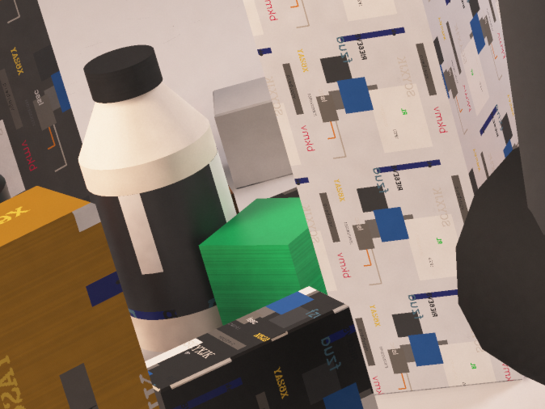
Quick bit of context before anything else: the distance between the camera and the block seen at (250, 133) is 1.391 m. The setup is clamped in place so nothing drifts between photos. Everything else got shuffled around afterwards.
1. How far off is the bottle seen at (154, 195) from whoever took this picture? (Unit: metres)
1.213
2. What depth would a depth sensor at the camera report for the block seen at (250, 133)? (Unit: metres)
1.391
